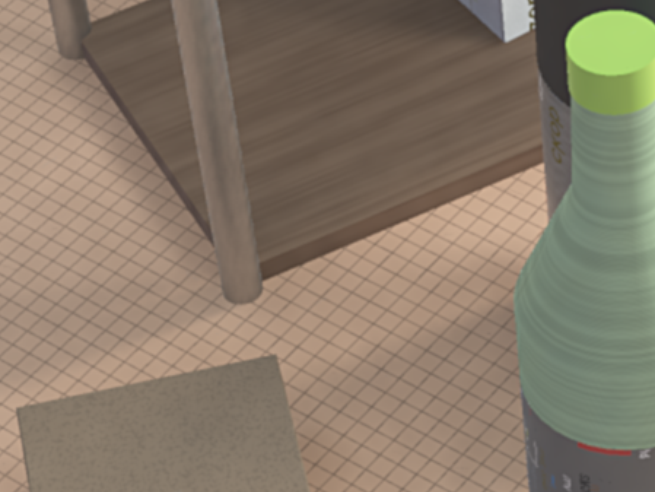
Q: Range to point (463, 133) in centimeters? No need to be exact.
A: approx. 141 centimeters
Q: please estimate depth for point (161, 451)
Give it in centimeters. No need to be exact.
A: approx. 125 centimeters
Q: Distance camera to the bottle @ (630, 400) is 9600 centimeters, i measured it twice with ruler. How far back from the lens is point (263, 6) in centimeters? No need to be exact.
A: approx. 149 centimeters
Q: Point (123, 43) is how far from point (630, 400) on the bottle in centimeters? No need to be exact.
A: approx. 47 centimeters
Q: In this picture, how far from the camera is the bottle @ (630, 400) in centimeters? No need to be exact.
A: About 108 centimeters, going by the photo. Is 9600 centimeters a typo?
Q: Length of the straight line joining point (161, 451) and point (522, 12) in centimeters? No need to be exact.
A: approx. 31 centimeters
